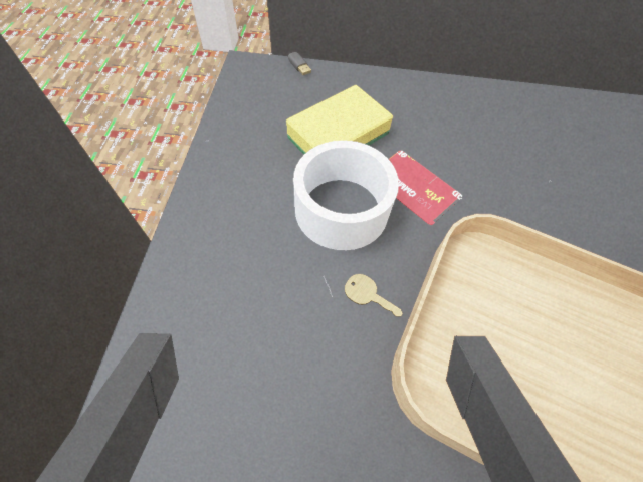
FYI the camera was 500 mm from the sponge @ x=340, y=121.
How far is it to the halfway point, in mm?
250
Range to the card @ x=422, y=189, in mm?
488
